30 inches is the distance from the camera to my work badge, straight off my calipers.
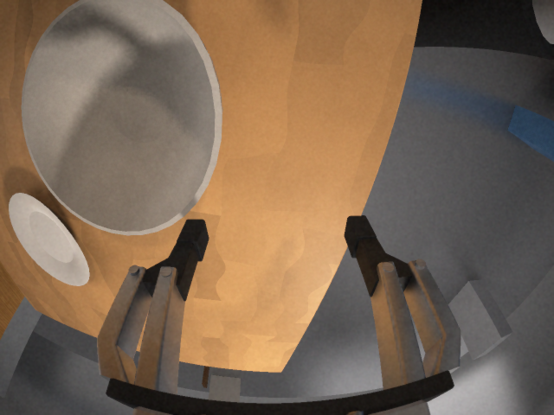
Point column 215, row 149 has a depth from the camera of 4 inches.
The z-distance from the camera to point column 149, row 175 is 6 inches.
